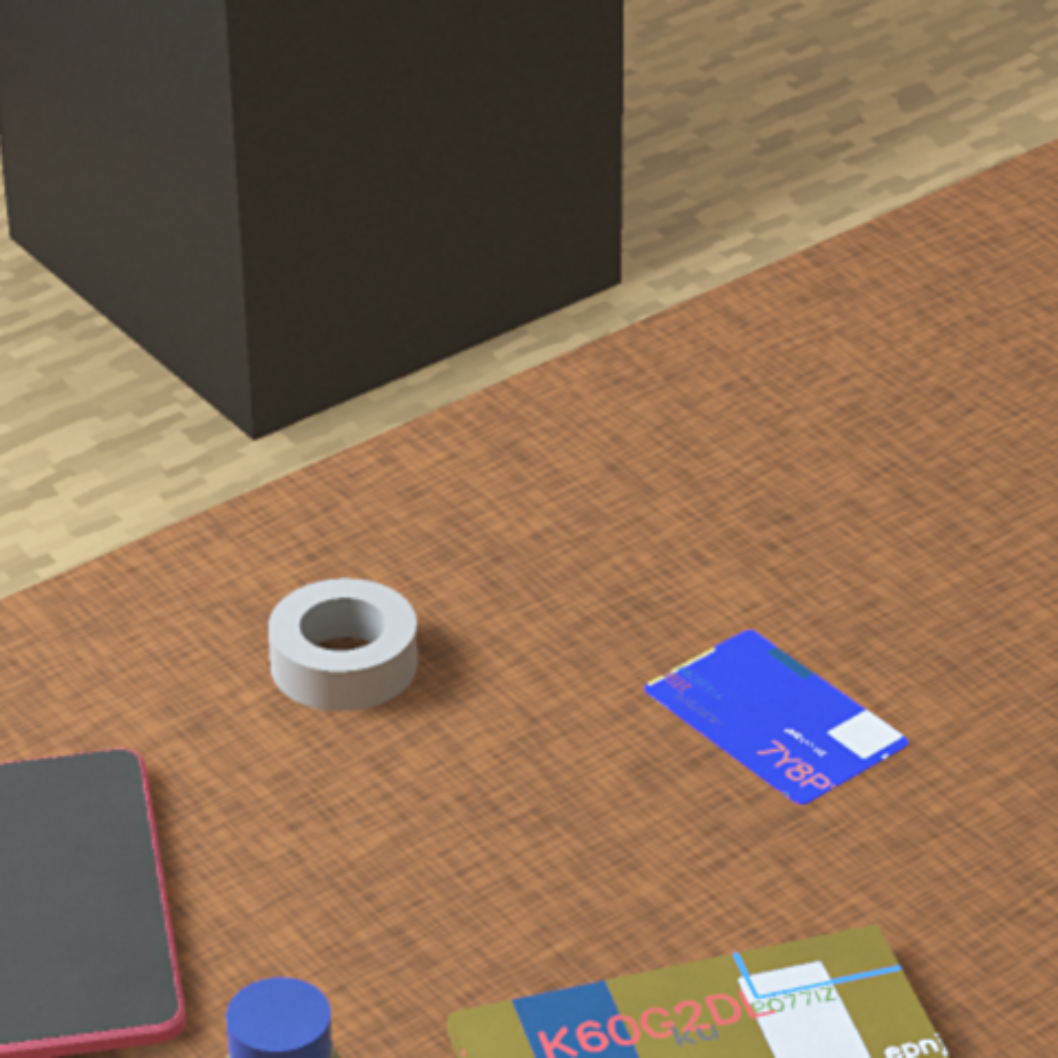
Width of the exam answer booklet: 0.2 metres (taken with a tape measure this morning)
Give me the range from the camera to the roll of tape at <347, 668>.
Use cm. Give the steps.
True size ≈ 5.3 cm
Endpoints: (270, 645), (415, 645)
Size in pixels = 415 − 270 = 145 px
Focal length ≈ 3680 px
Depth = focal length × true size ÷ size in pixels = 3680 × 5.3 ÷ 145 = 134.5 cm
